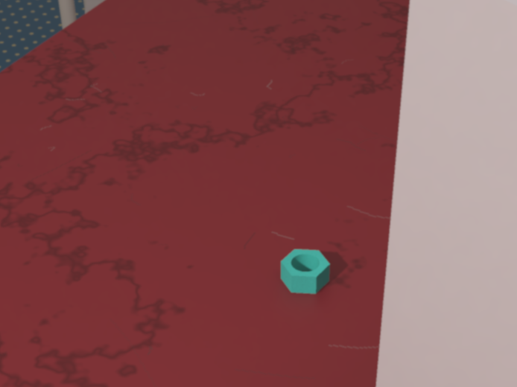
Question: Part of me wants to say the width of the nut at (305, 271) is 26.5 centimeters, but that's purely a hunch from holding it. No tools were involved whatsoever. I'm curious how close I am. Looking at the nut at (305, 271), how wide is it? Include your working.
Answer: Depth ~ 37.0 cm
Edges: (281, 270), (329, 272)
Size in the image = sqrt((329 - 281)**2 + (272 - 270)**2) = 48 px
Focal length ~ 990 px
Physical size = depth * size in the image / focal length = 37.0 * 48 / 990 = 1.8 cm
